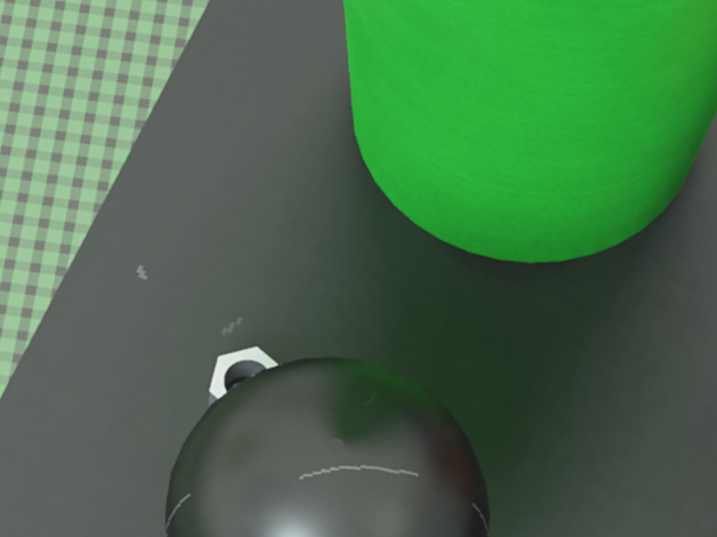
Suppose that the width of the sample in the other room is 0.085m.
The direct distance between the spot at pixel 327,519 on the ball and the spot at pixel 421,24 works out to 0.066m.
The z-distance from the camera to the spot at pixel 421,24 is 0.503m.
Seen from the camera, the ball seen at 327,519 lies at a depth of 0.488m.
